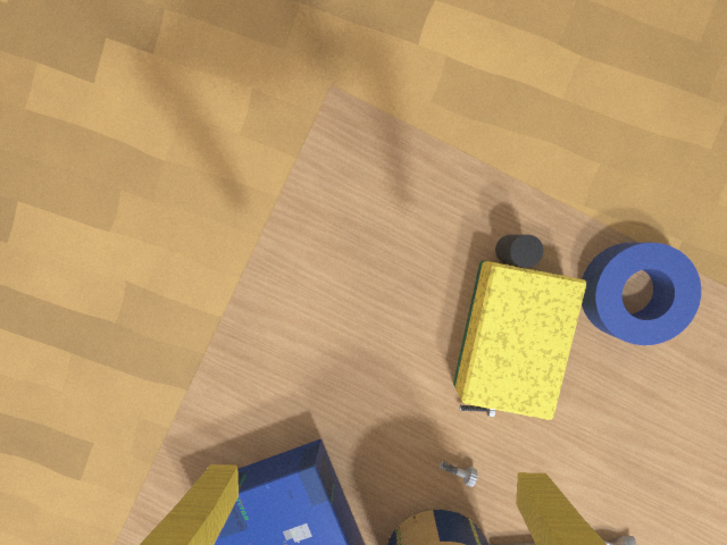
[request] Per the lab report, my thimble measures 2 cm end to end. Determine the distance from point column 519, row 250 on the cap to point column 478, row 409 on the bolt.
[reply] 11 cm.
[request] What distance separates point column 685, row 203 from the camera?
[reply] 25.8 cm.
